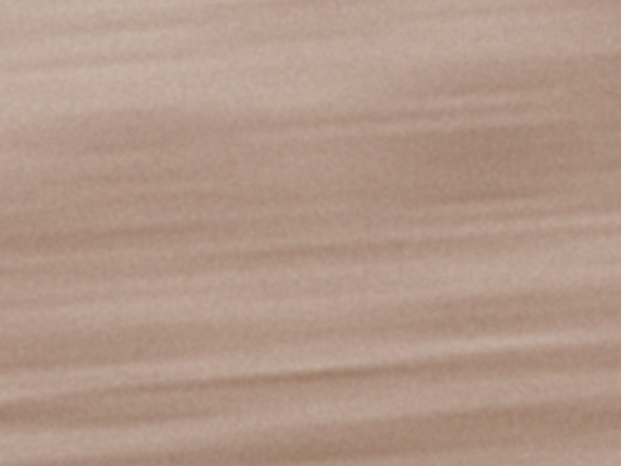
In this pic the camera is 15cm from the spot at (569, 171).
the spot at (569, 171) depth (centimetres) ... 15
